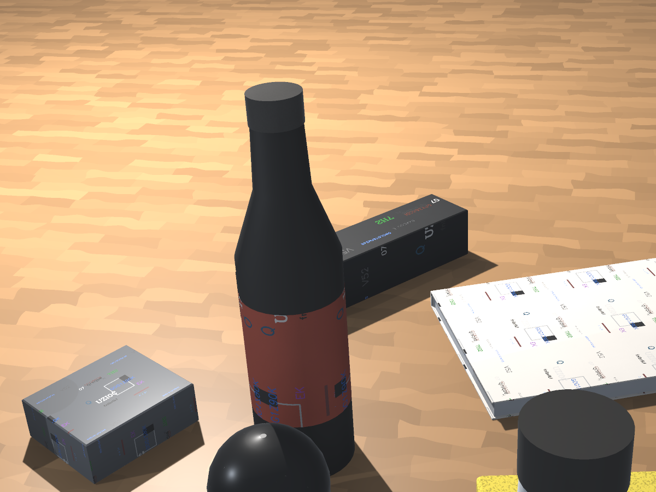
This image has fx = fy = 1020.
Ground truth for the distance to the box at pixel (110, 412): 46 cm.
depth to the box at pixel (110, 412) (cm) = 46
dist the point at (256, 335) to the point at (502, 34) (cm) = 68.1
